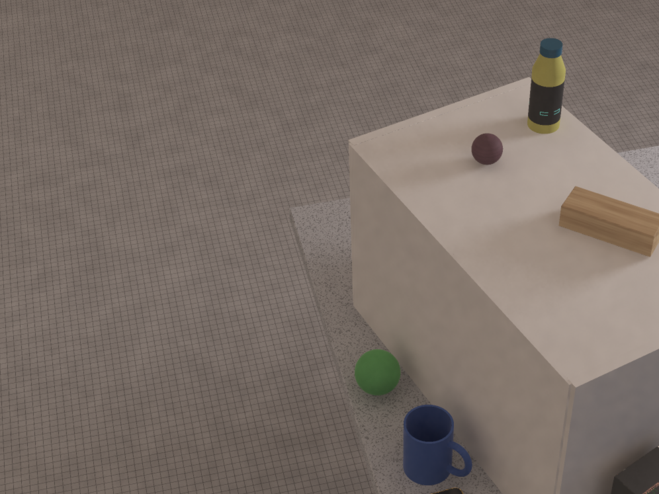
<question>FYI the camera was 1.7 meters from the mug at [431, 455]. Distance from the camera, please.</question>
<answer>1.7 meters</answer>
